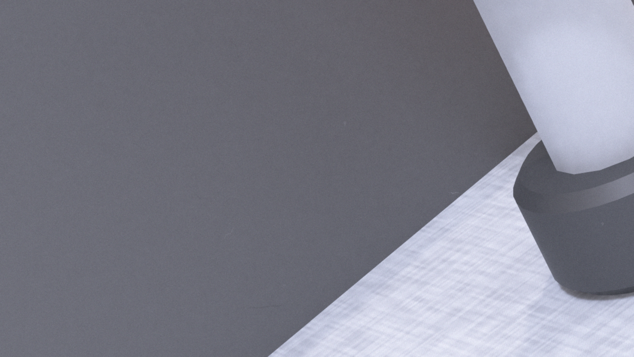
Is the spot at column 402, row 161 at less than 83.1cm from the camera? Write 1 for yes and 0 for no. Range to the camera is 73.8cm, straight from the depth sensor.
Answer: 1
